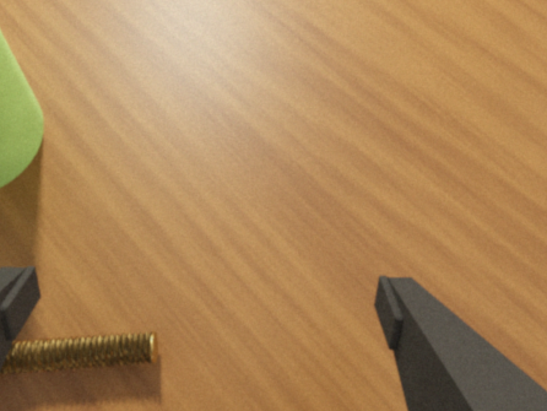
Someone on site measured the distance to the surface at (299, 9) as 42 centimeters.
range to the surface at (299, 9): 42 centimeters
